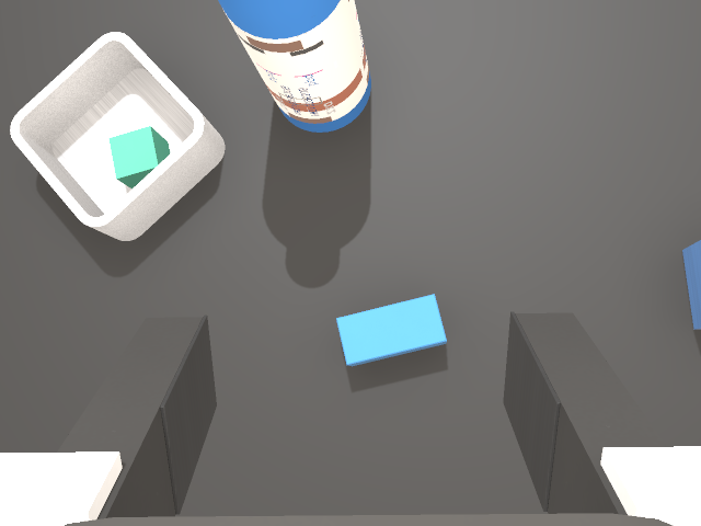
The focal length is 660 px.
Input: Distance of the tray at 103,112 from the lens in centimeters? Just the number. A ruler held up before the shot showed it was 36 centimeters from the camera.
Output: 36
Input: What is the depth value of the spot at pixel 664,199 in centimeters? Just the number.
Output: 31.5
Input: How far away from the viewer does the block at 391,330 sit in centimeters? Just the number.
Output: 30
